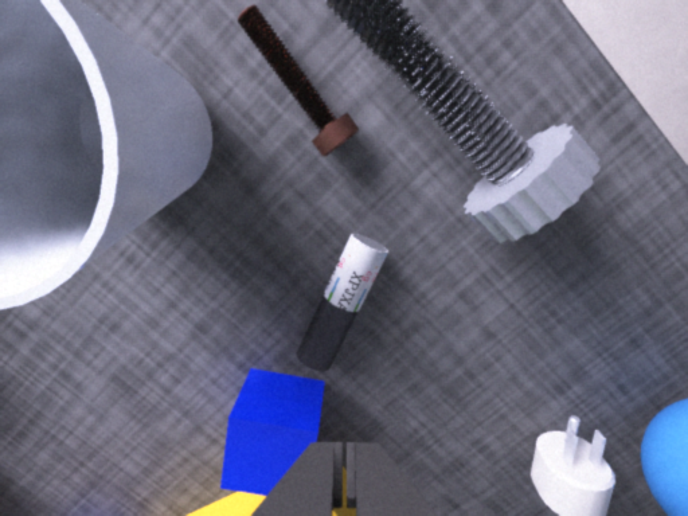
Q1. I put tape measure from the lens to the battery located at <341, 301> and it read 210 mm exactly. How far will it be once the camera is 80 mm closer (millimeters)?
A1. 130 mm

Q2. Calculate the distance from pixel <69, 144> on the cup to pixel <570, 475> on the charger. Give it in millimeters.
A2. 303 mm

